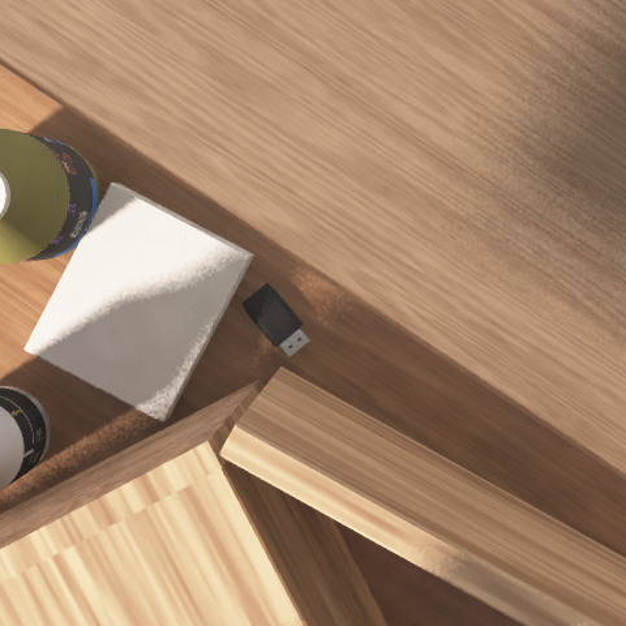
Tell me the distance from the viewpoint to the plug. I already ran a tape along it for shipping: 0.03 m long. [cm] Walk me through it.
Physical size ≈ 3.0 cm (your figure)
Opposite edges: (254, 293), (299, 348)
Size in the image = sqrt((299 - 254)^2 + (348 - 293)^2) = 71 px
Focal length ≈ 2360 px
Depth = focal length * physical size / size in the image = 2360 * 3.0 / 71 = 99.7 cm
